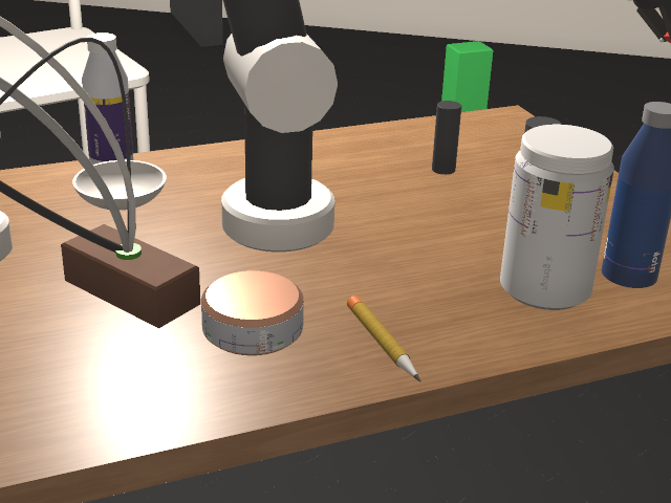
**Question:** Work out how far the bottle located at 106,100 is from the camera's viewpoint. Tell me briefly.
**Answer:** 108.6 cm from the camera.

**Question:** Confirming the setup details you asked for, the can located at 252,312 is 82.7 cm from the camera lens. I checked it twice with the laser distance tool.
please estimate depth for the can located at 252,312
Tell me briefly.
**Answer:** You said it's 82.7 cm.

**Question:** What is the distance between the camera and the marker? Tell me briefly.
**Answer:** It's 84.6 cm away.

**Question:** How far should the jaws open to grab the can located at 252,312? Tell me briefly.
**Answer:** 8.3 cm

